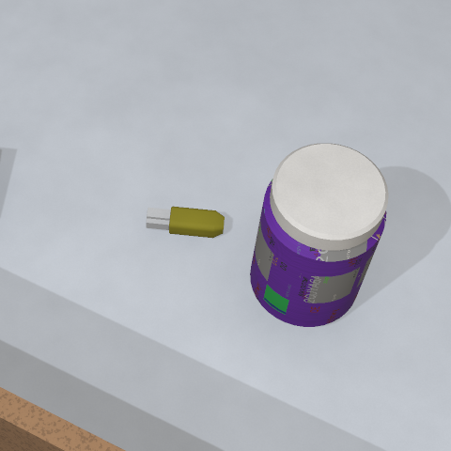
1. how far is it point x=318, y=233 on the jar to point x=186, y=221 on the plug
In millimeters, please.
It comes to 130 millimetres.
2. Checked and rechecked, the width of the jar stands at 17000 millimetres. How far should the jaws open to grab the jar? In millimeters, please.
I think there's been a mix-up: it looks like 64 millimetres, not 17000 millimetres.
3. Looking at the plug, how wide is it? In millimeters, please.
Looks like 17 millimetres.
